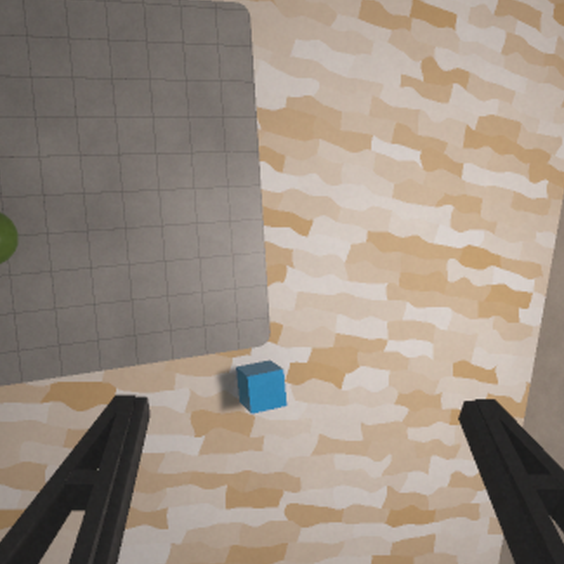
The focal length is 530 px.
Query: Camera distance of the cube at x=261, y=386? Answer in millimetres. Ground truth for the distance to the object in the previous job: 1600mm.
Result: 430 millimeters
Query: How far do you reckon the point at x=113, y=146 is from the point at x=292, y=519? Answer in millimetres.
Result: 359 millimeters
